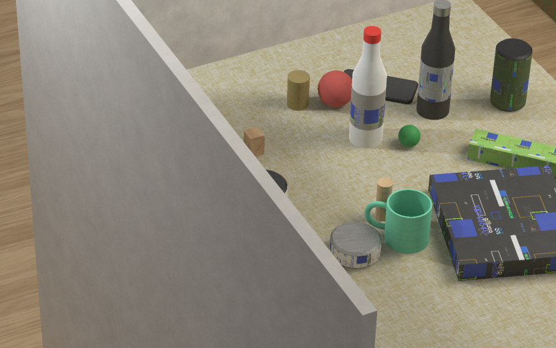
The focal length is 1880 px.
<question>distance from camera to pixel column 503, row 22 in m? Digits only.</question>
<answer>4.86</answer>
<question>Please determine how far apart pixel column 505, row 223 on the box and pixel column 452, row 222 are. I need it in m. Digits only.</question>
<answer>0.09</answer>
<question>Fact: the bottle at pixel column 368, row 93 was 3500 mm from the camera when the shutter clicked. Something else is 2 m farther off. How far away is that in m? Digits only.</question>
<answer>5.5</answer>
